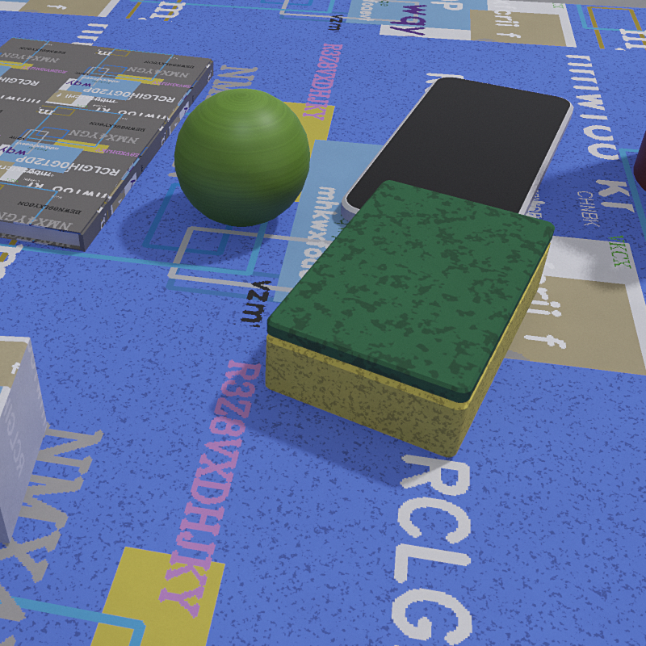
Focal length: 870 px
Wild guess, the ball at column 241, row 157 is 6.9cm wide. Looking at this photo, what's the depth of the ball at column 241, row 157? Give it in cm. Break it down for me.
Physical span ≈ 5.4 cm
Endpoints: (174, 157), (309, 157)
Span in the image = 309 − 174 = 135 px
Distance = focal length × physical span ÷ span in the image = 870 × 5.4 ÷ 135 = 34.8 cm
